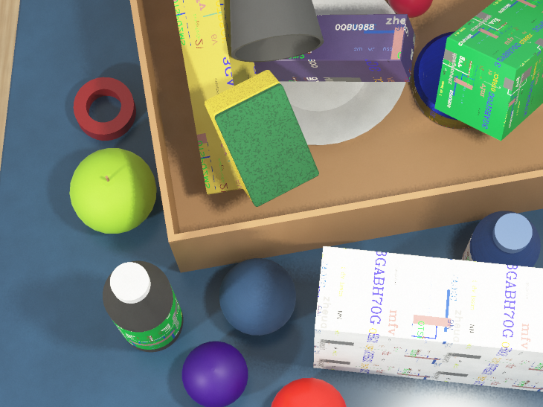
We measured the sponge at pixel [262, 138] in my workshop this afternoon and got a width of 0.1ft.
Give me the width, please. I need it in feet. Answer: 0.1ft
